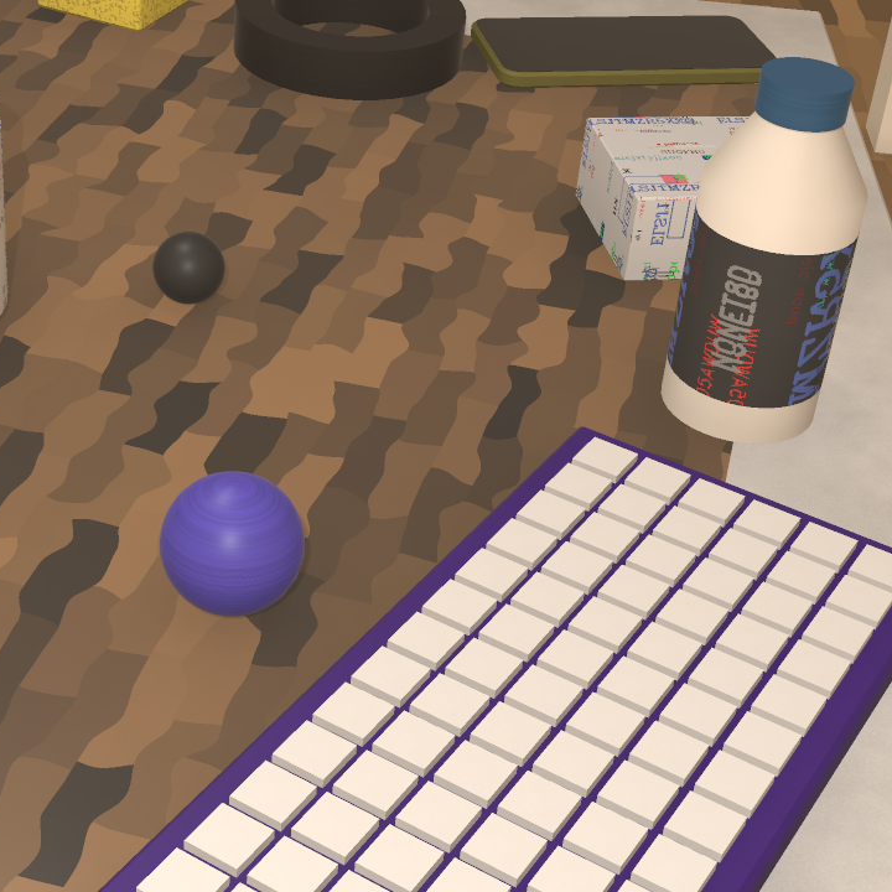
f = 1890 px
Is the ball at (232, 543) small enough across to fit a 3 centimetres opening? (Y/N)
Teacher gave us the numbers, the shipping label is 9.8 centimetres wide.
N.

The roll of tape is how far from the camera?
86.5 centimetres, roughly.

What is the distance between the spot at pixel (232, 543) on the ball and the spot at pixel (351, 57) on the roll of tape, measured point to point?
approx 38.8 centimetres

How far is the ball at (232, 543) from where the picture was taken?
The camera is 53.7 centimetres from the ball at (232, 543).

